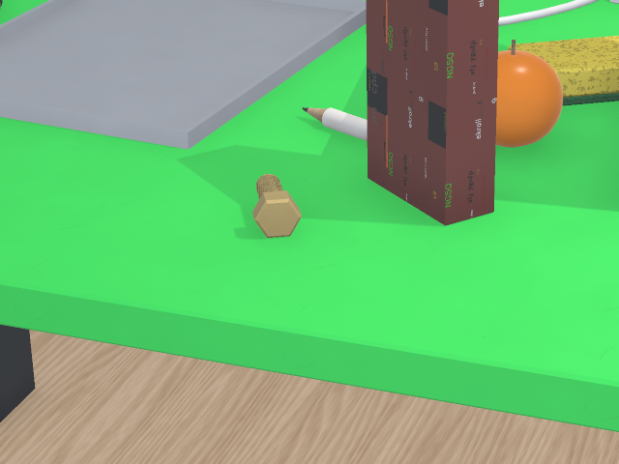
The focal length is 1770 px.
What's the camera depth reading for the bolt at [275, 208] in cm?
106.1 centimeters.

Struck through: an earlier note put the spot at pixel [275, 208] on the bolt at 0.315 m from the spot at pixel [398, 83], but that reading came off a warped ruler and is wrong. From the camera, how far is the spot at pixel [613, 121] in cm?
123 centimeters.

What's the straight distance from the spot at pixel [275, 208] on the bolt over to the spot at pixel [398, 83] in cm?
11.1 centimeters.

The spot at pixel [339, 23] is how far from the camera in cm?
139.8 centimeters.

